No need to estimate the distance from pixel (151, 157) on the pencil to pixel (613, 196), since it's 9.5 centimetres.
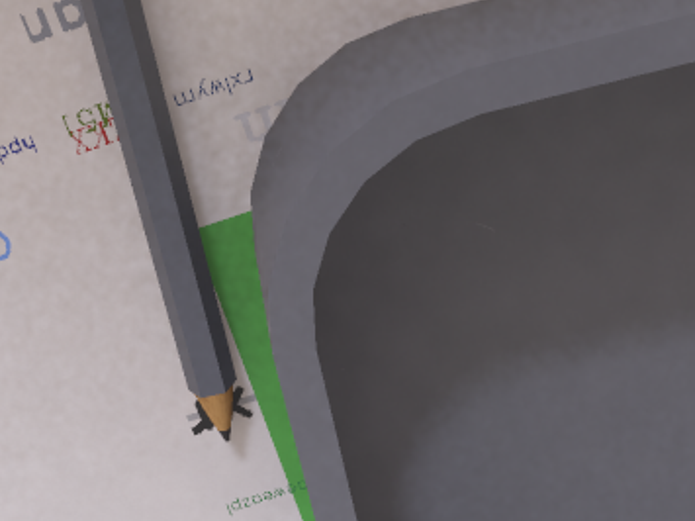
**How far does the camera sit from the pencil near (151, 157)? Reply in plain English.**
Depth: 18.6 centimetres.

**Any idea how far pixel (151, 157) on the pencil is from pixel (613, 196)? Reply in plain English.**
It's 9.5 centimetres, as stated.

